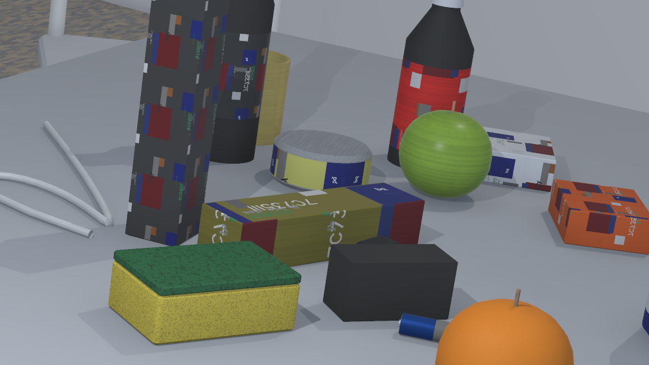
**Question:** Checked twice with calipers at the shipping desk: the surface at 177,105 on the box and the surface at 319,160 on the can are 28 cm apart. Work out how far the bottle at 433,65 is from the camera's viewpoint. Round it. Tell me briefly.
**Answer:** 181 cm.

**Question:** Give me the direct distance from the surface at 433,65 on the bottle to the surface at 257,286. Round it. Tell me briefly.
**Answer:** Straight line: 60 cm.

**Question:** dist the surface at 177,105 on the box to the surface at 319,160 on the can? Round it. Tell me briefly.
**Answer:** The stated value is 28 cm.

